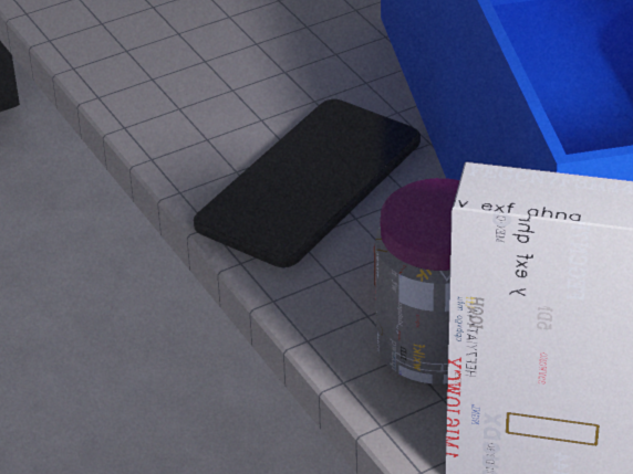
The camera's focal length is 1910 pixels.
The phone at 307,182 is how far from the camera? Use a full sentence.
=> The camera is separated from the phone at 307,182 by 1.192 metres.
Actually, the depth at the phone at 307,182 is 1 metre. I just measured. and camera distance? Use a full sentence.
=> The camera is separated from the phone at 307,182 by 1 metre.
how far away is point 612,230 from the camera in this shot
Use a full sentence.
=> Measured from the camera, point 612,230 is 0.734 metres away.
